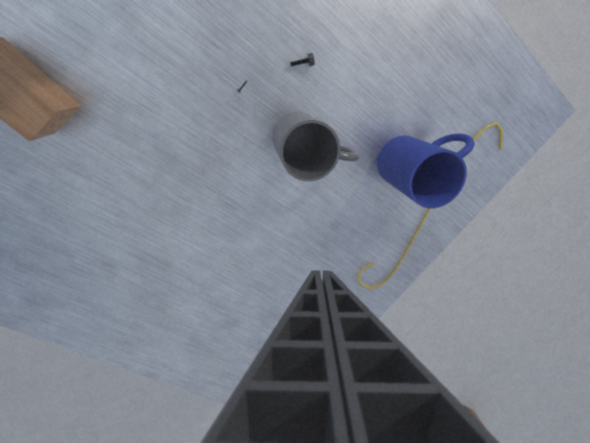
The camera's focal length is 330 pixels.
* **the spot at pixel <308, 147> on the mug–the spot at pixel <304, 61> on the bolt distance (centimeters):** 10.5
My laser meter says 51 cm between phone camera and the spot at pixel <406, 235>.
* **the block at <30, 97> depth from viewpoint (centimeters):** 31.7
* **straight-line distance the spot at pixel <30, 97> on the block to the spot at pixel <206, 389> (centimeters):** 50.1
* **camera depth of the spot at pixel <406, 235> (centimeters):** 51
